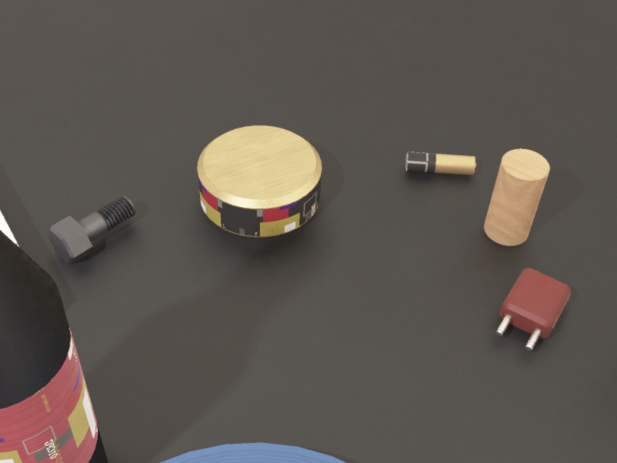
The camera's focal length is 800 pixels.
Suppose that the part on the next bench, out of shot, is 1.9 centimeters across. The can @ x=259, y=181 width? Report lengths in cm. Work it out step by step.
Depth ≈ 53.1 cm
Endpoints: (198, 181), (320, 181)
Size in the image = 320 − 198 = 122 px
Real size = depth × size in the image / focal length = 53.1 × 122 / 800 = 8.1 cm
